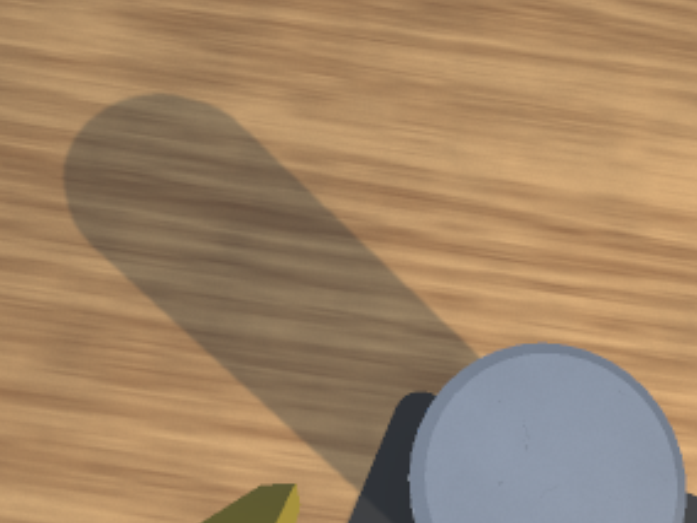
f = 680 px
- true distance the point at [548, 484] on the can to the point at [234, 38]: 282 millimetres
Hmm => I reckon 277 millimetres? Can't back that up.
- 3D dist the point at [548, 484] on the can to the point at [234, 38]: 282 millimetres
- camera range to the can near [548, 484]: 164 millimetres
